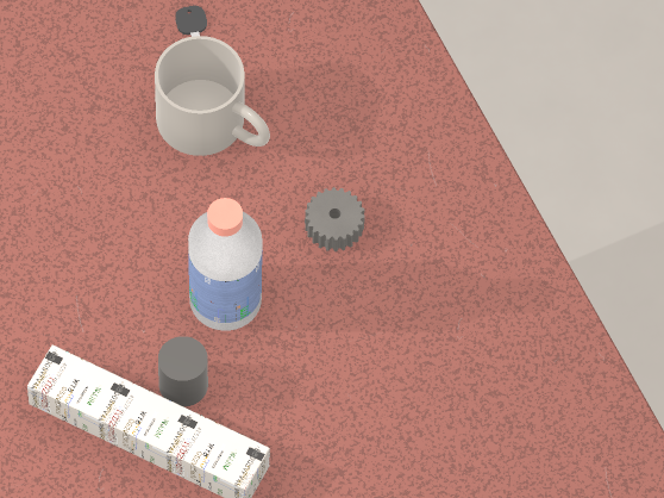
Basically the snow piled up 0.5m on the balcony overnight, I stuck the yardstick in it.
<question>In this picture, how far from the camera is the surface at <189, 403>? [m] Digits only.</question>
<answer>3.62</answer>
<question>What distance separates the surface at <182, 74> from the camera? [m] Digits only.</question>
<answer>3.76</answer>
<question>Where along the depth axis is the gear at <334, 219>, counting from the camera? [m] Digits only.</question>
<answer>3.69</answer>
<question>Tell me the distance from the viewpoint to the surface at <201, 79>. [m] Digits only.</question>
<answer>3.78</answer>
